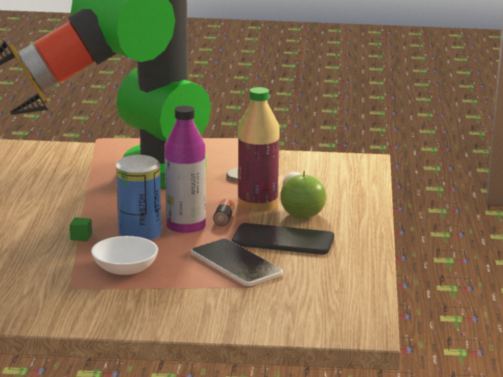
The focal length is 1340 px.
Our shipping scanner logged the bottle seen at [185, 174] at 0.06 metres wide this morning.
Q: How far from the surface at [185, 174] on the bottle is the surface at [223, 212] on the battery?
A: approx. 0.1 metres
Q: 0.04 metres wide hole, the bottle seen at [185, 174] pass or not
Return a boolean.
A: false
